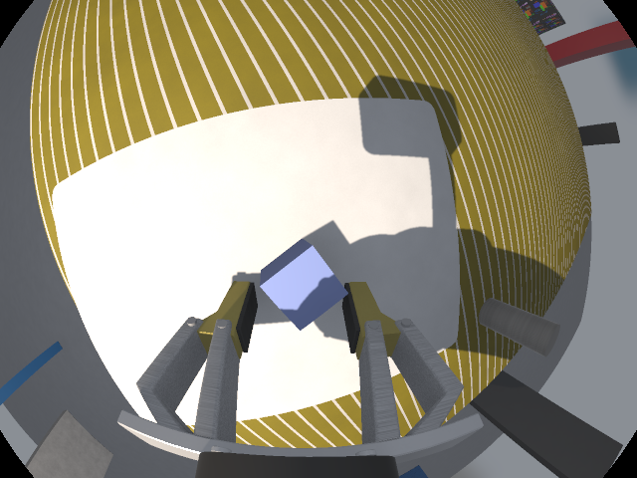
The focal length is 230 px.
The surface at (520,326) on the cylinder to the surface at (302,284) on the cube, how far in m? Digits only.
0.188
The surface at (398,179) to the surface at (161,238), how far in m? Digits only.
0.153
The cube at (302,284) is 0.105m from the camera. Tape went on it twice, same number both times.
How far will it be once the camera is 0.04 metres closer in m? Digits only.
0.065
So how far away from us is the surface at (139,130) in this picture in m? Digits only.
0.103
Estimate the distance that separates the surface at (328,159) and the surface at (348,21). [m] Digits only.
0.124
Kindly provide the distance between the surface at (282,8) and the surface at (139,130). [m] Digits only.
0.135
